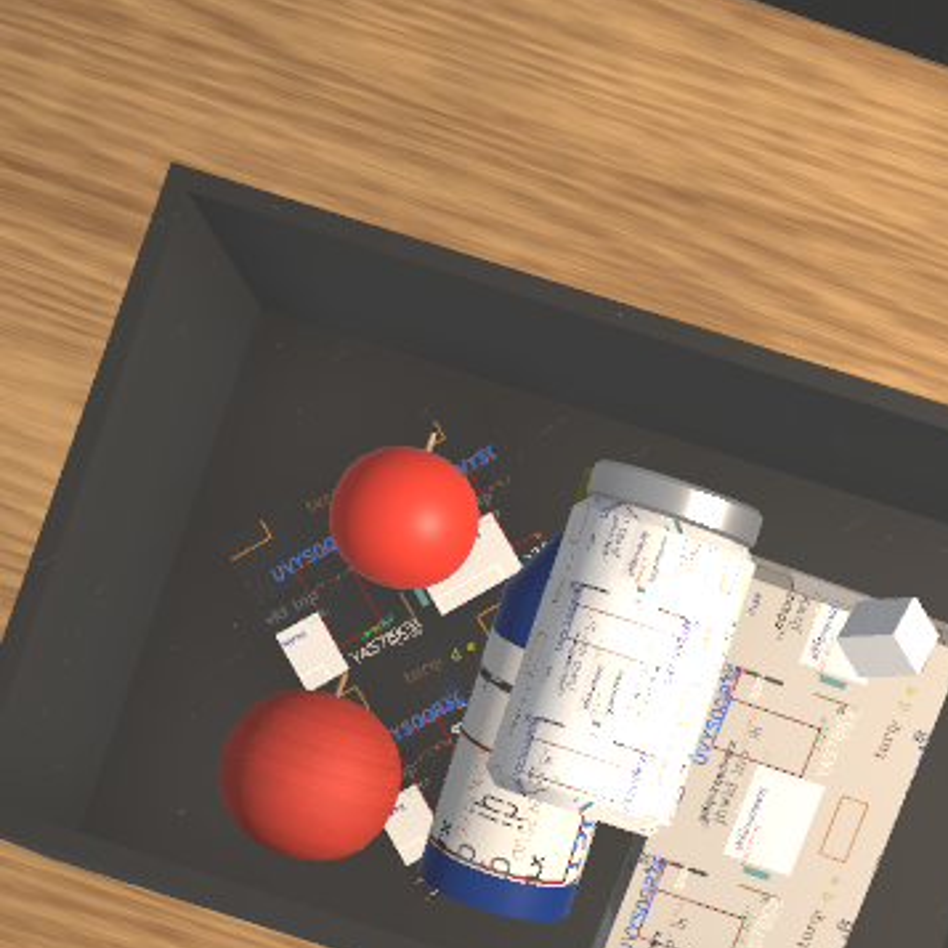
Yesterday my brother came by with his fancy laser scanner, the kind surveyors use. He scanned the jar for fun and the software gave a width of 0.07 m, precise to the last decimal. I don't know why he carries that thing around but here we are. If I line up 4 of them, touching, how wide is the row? 0.28 m
